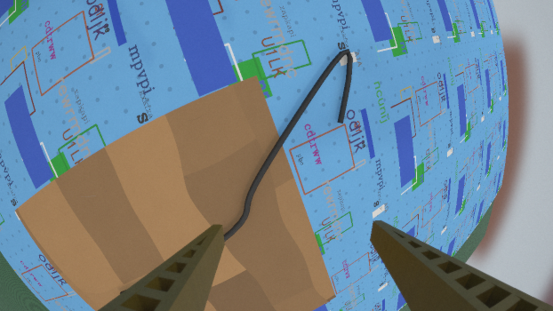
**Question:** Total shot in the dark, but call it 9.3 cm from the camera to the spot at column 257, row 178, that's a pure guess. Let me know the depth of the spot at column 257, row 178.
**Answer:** approx. 17.6 cm

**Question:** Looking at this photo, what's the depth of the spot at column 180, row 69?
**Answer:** approx. 14.2 cm

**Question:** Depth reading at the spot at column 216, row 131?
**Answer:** approx. 16.2 cm

